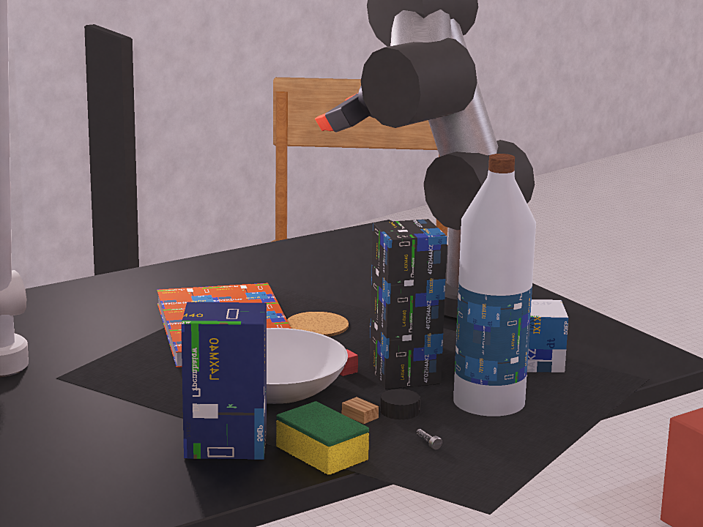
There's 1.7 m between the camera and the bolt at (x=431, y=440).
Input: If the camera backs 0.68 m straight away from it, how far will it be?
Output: 2.38 m
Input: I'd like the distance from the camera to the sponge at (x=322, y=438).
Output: 1.64 m
